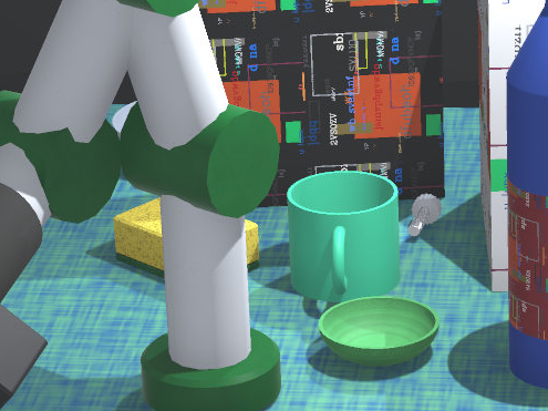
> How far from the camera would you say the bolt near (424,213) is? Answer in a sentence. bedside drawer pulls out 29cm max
The depth at the bolt near (424,213) is 246cm.
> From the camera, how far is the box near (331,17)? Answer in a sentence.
The depth at the box near (331,17) is 246cm.
